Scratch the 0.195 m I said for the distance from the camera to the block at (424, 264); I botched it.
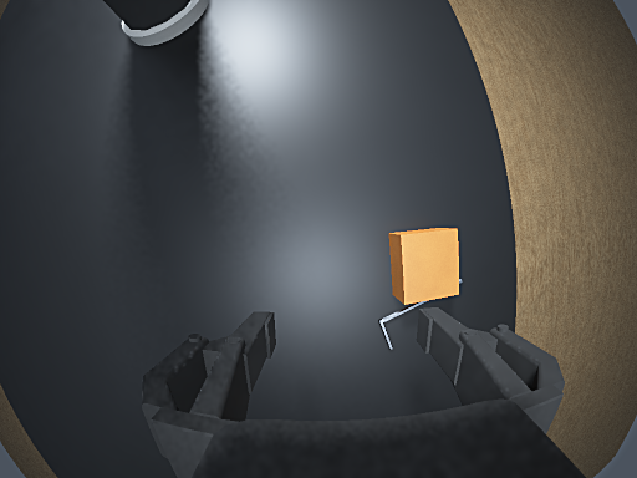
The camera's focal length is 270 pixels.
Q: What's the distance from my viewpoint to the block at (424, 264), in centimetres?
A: 17.4 centimetres
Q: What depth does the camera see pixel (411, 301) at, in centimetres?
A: 17.5 centimetres
